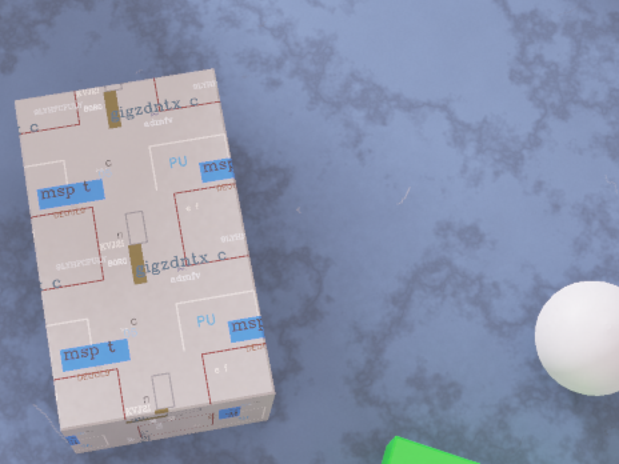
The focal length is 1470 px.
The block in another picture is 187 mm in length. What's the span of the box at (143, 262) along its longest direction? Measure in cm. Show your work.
Distance ≈ 54.2 cm
Edges: (113, 85), (172, 436)
Apparent size = sqrt((172 - 113)^2 + (436 - 85)^2) = 356 px
Real size = distance * apparent size / focal length = 54.2 * 356 / 1470 = 13.1 cm
